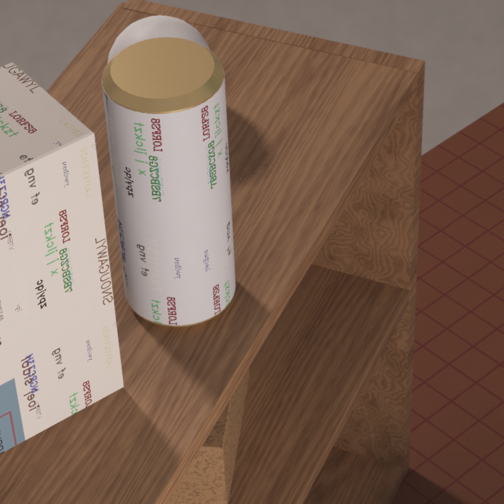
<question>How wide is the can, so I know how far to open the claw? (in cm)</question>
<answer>about 5.2 centimeters</answer>
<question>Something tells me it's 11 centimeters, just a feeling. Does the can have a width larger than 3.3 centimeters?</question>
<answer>yes</answer>
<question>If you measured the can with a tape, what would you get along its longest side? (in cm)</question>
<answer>about 13.9 centimeters</answer>
